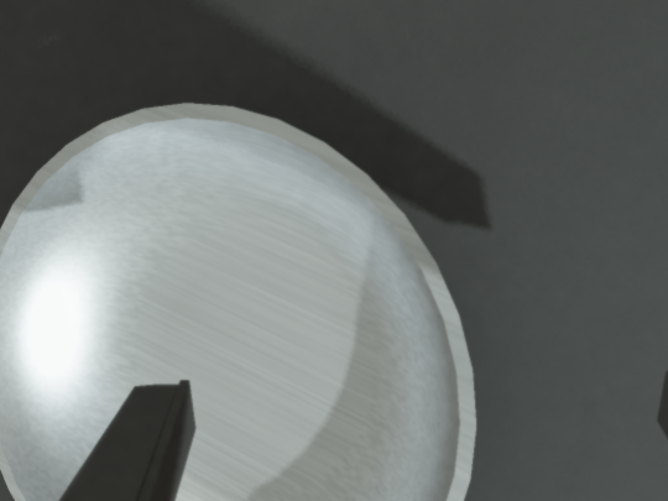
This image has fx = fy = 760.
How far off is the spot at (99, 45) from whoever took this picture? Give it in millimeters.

Approximately 192 millimetres.

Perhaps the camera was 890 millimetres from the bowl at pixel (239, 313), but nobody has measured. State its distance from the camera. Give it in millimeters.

Approximately 181 millimetres.

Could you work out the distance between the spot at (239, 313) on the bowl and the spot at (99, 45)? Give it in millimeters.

Approximately 76 millimetres.

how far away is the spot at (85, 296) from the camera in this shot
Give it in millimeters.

Approximately 189 millimetres.

